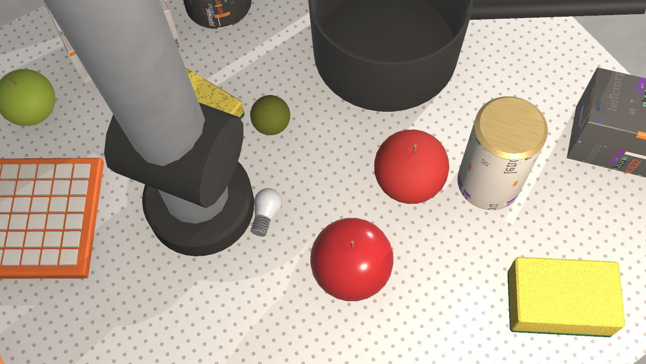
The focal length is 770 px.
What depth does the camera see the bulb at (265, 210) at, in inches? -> 30 in.
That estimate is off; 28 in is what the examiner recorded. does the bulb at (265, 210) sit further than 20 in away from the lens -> yes
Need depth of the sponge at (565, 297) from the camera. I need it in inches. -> The depth is 26 in.
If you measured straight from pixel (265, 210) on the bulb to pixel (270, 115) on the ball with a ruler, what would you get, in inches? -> I get 4 in.
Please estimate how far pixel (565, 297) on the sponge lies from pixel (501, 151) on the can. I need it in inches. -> 5 in
